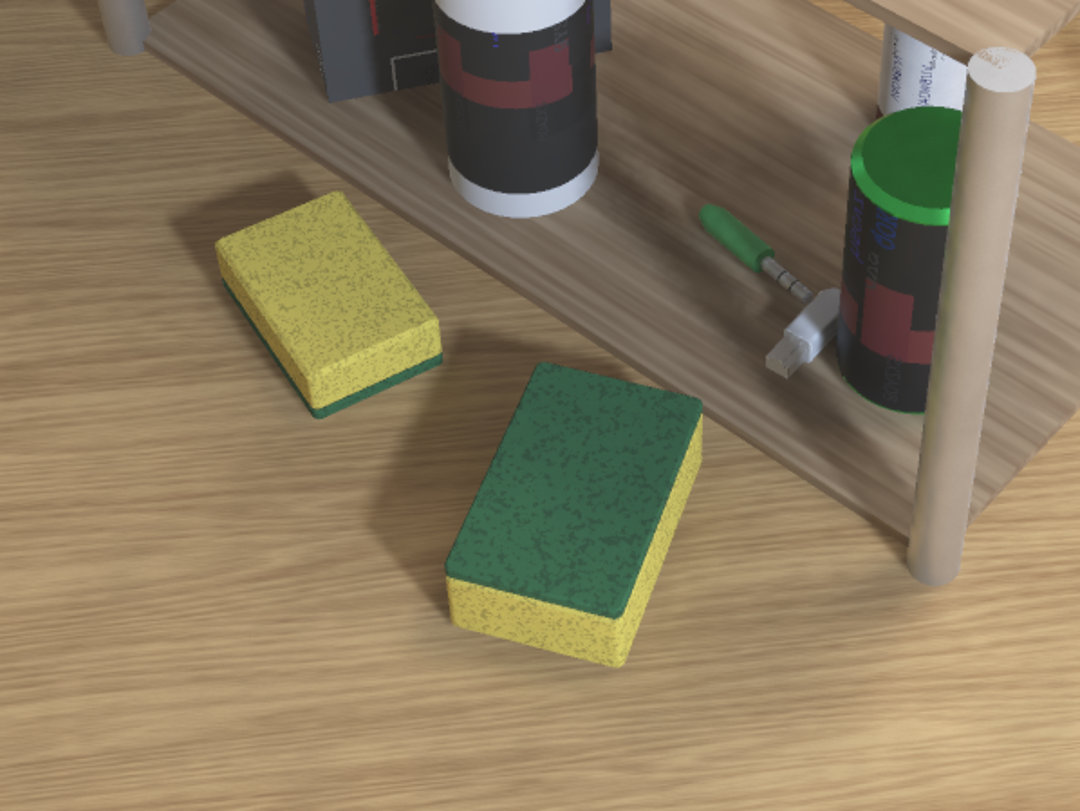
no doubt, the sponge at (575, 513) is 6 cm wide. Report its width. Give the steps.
Real size ≈ 6.0 cm (as stated)
Answer: 6.0 cm
